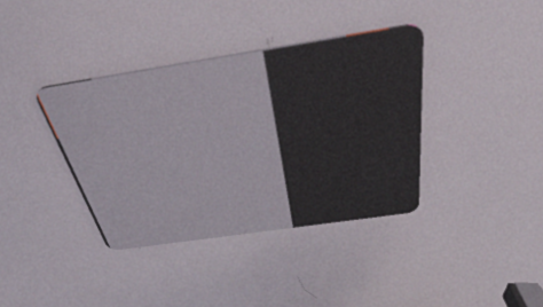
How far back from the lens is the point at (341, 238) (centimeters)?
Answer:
Approximately 15.1 cm.
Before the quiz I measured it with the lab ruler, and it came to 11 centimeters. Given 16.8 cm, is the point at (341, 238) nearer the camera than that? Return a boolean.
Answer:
true
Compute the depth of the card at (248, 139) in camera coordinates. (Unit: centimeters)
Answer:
Depth: 9.3 cm.
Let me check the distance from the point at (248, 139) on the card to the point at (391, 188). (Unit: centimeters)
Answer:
I get 2.9 cm.
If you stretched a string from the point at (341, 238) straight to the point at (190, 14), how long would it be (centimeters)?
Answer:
Straight line: 5.6 cm.
